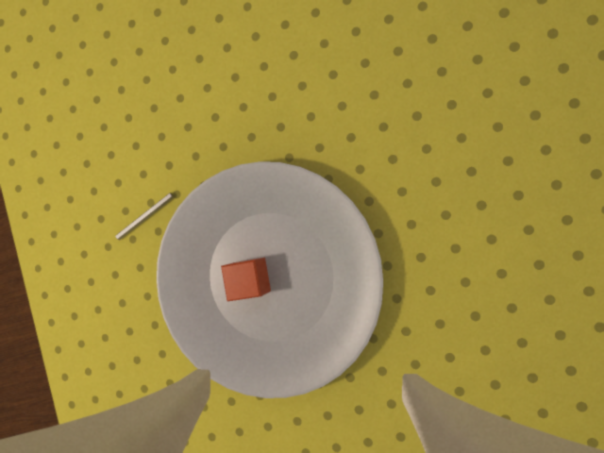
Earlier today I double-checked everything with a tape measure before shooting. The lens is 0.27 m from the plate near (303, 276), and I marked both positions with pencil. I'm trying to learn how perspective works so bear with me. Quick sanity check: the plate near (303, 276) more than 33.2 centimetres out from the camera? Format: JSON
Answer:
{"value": false}
